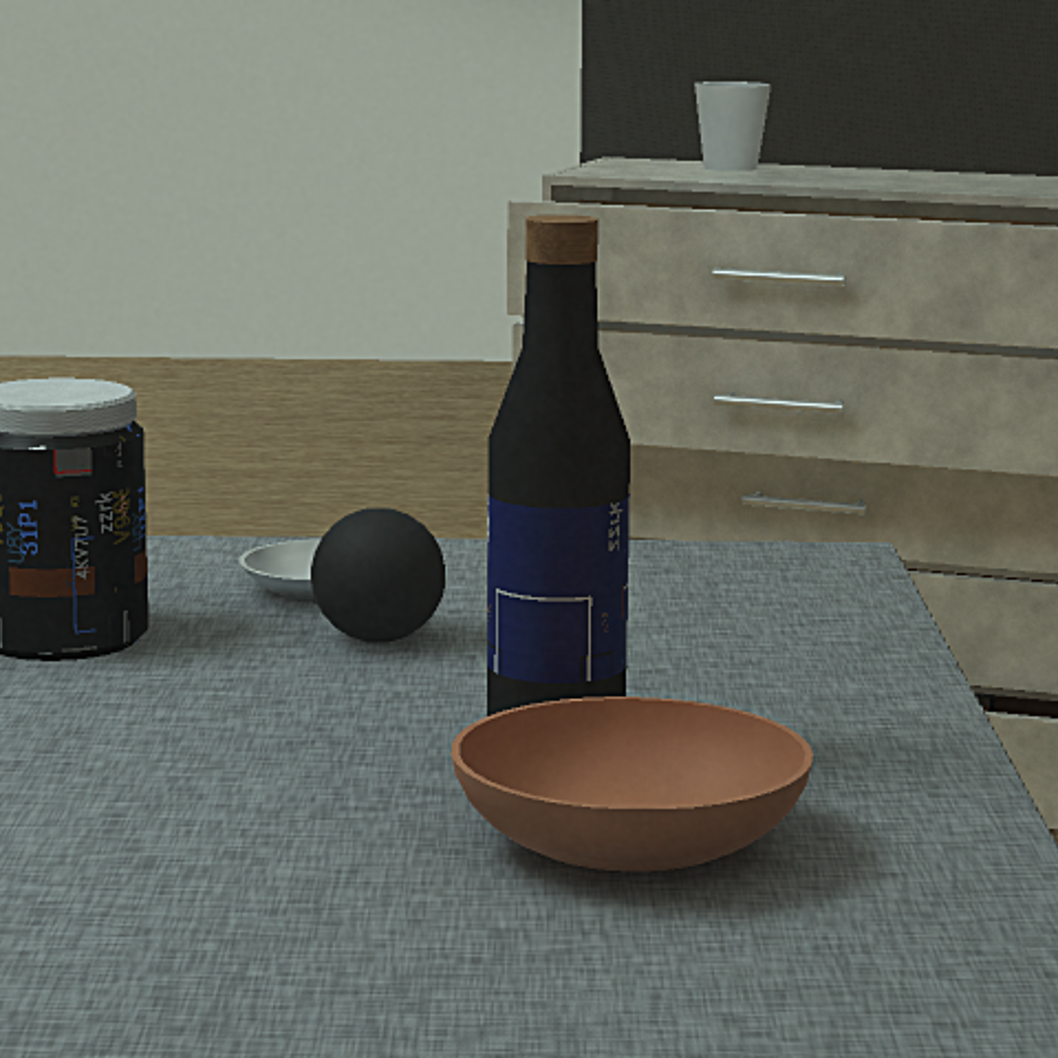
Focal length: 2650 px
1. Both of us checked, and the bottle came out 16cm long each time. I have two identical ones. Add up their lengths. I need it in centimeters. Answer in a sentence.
It works out to 32cm.
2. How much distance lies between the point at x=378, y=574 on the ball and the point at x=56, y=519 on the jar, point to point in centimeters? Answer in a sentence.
It comes to 12.2cm.
